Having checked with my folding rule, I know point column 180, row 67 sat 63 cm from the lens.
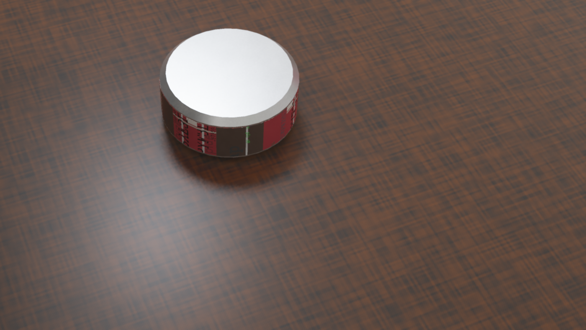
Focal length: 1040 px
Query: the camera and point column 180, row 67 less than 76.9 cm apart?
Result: Yes.
